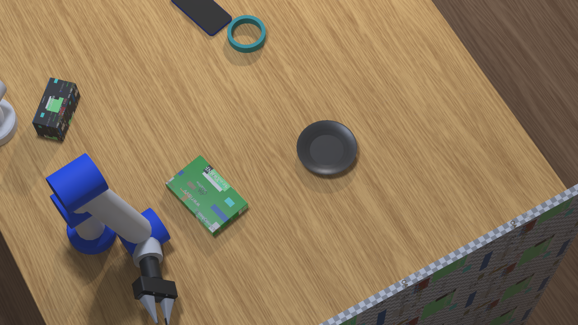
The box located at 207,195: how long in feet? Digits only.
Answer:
0.6
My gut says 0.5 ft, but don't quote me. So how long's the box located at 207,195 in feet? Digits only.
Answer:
0.6
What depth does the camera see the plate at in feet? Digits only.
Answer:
9.2
